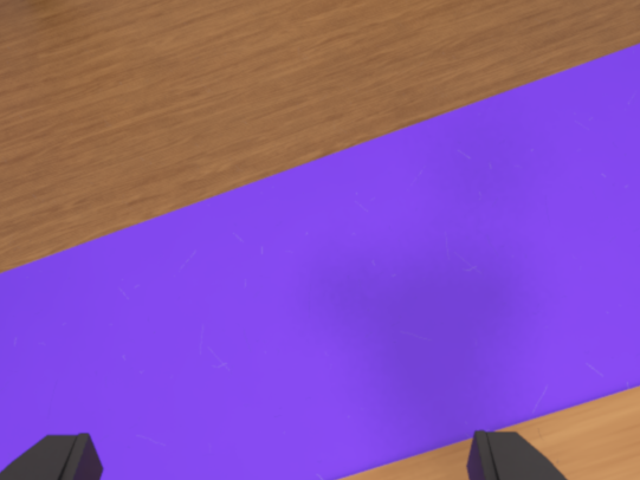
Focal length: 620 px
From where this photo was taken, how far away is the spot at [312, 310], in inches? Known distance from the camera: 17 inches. 17 inches
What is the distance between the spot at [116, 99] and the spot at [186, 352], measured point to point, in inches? 56.4 inches
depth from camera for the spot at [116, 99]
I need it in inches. 67 inches
